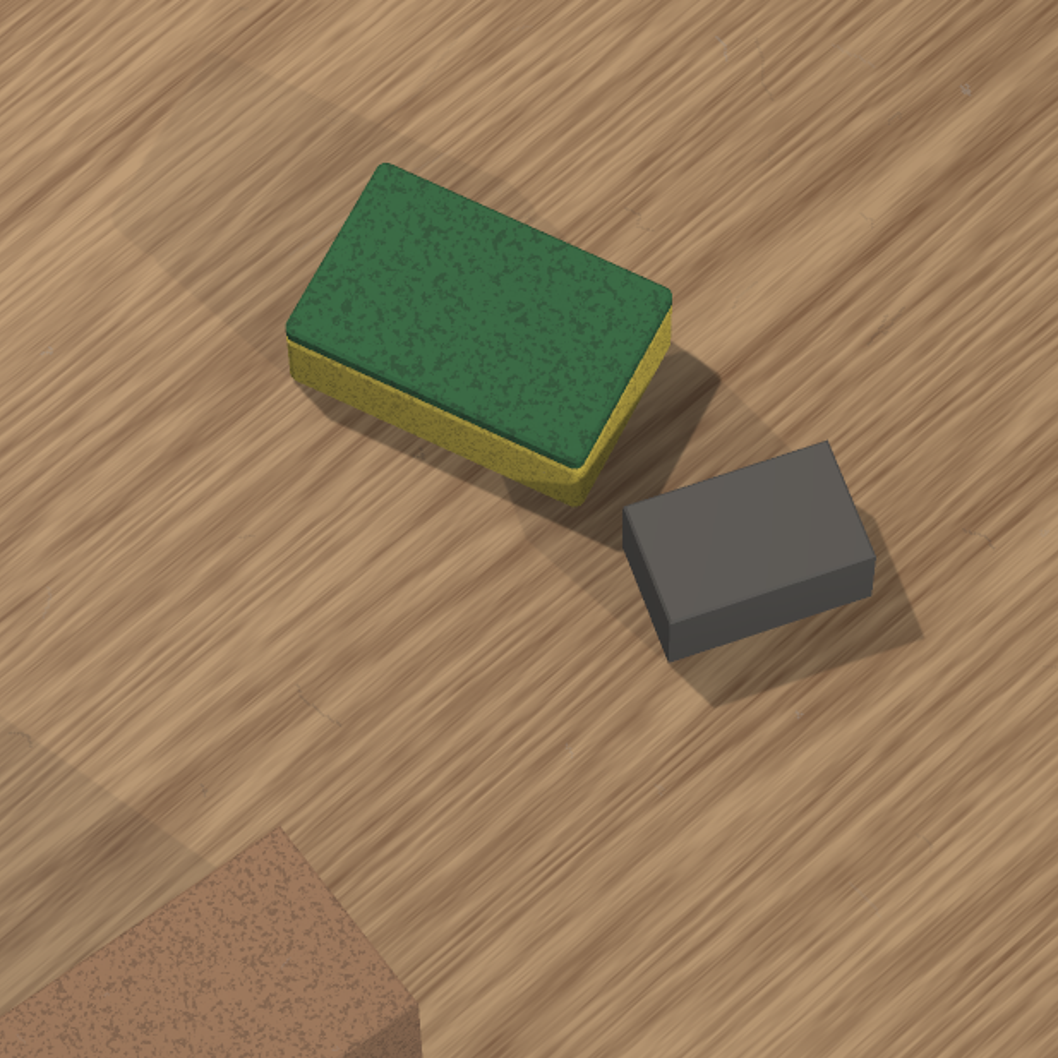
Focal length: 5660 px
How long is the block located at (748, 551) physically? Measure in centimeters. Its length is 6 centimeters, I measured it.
6 centimeters

